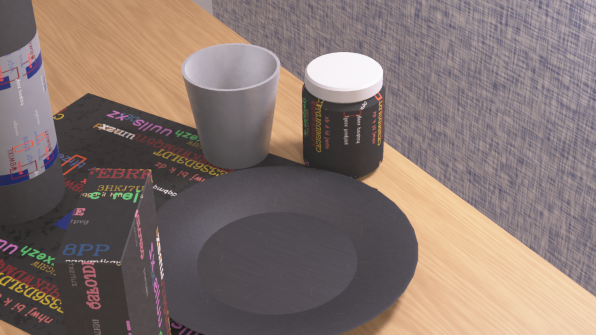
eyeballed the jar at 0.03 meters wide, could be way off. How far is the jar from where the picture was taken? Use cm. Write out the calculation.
Actual span ≈ 7.1 cm
Edge pixels: (302, 113), (384, 116)
Span in pixels = sqrt((384 - 302)^2 + (116 - 113)^2) = 82 px
Focal length ≈ 1020 px
Distance = focal length * actual span / span in pixels = 1020 * 7.1 / 82 = 88.3 cm
